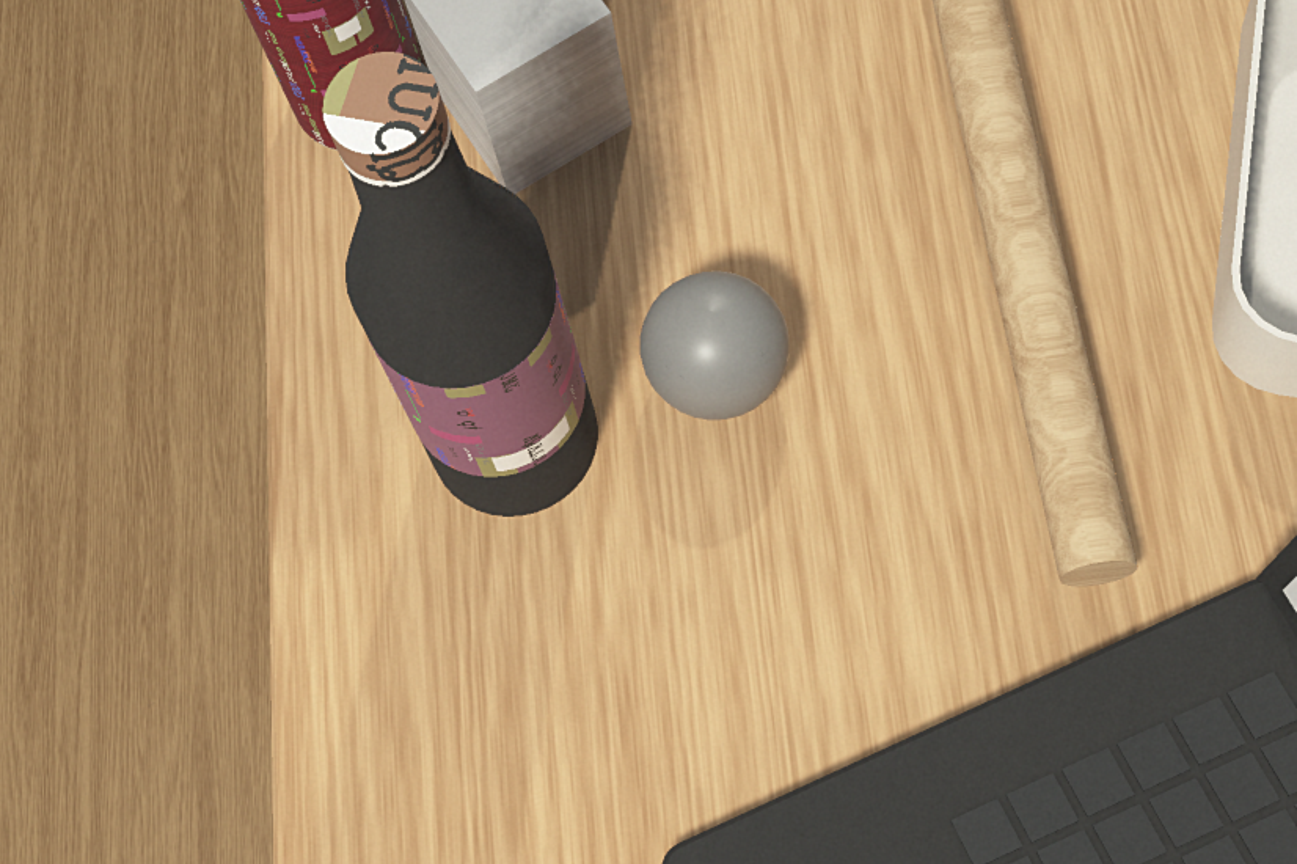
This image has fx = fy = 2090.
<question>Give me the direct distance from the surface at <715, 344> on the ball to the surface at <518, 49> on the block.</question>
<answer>12.2 cm</answer>
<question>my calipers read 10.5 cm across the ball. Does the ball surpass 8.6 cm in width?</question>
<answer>yes</answer>
